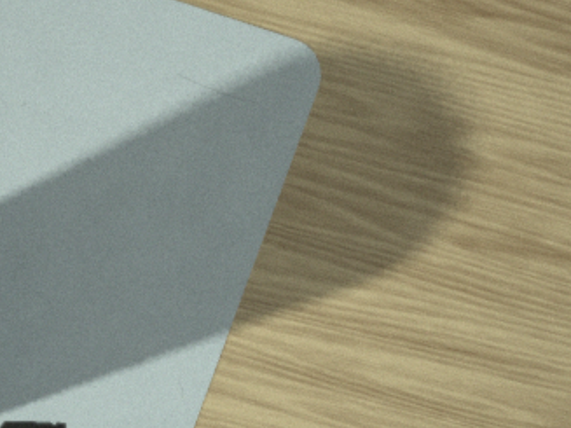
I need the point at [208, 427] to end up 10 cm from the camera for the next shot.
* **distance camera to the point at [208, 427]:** 20 cm
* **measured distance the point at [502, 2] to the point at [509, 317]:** 9 cm
